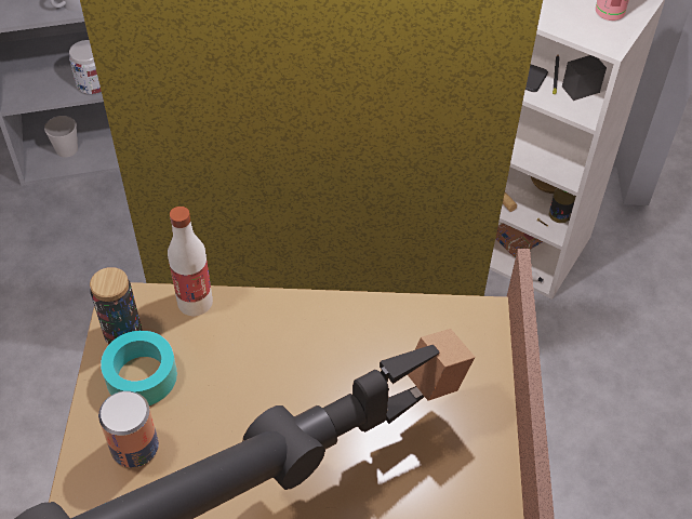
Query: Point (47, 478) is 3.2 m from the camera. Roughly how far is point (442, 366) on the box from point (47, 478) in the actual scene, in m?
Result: About 1.66 m
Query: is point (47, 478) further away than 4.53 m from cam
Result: No
